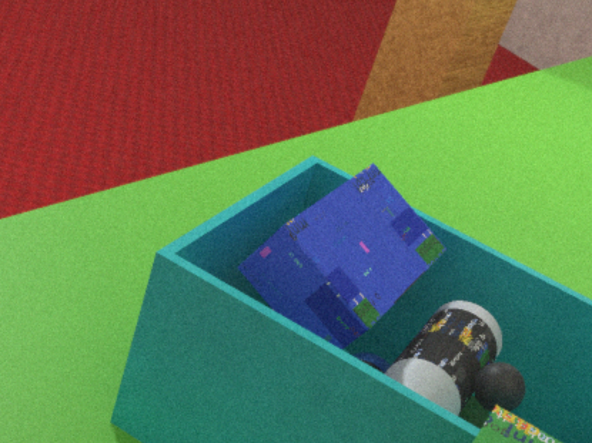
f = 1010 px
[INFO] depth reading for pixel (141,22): 381.3 cm
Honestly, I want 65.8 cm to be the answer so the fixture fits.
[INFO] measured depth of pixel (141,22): 381.3 cm
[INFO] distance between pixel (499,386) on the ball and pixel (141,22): 325.7 cm
